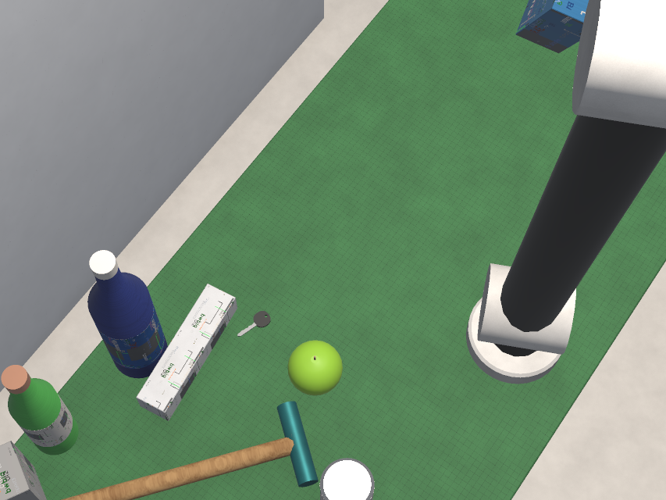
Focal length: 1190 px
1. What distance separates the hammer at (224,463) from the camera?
1.54 meters
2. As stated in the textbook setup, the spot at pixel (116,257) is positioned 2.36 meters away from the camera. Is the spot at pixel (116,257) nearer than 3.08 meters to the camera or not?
Yes
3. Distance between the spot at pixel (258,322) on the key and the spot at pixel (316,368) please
0.14 meters
